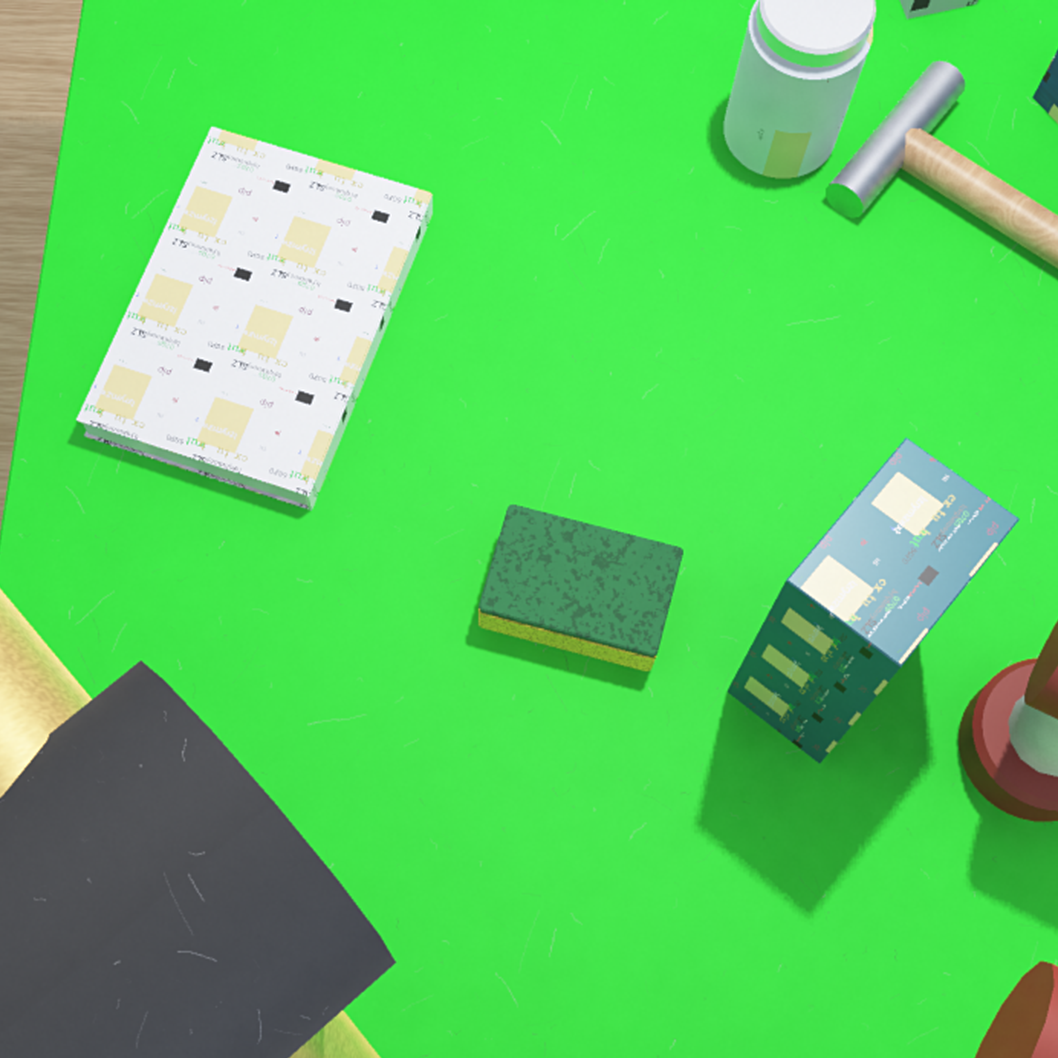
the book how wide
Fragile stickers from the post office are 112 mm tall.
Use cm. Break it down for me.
Depth ~ 98.0 cm
Endpoints: (146, 269), (371, 361)
Size in pixels = sqrt((371 - 146)**2 + (361 - 269)**2) = 243 px
Focal length ~ 1680 px
Real size = depth * size in pixels / focal length = 98.0 * 243 / 1680 = 14.2 cm
